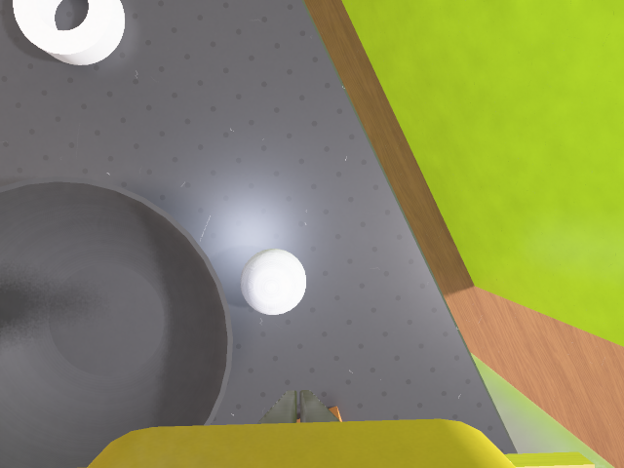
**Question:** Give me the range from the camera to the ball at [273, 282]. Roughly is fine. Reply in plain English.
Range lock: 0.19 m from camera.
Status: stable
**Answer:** The ball at [273, 282] sits 0.19 m from the camera.

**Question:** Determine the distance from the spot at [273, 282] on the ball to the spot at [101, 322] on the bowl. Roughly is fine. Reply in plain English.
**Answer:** In the real scene, the spot at [273, 282] on the ball and the spot at [101, 322] on the bowl are separated by 0.1 m, point to point.

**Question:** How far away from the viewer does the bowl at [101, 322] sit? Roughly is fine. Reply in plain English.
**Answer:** The range from the camera to the bowl at [101, 322] is 0.22 m.

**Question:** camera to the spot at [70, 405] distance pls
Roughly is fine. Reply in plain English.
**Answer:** The camera depth at the spot at [70, 405] is 0.21 m.

